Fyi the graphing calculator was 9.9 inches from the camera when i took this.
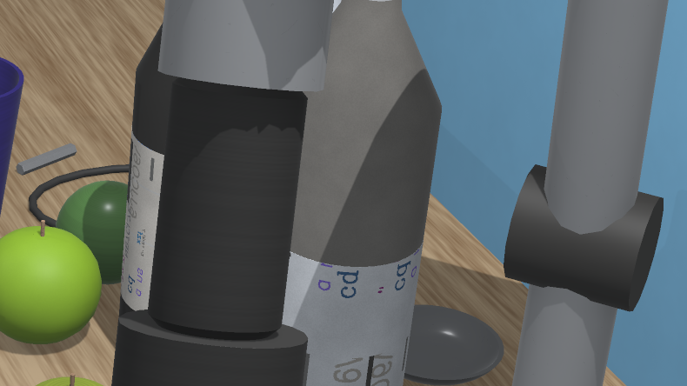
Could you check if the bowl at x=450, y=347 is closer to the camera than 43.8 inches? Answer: No
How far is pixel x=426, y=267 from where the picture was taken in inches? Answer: 58.6
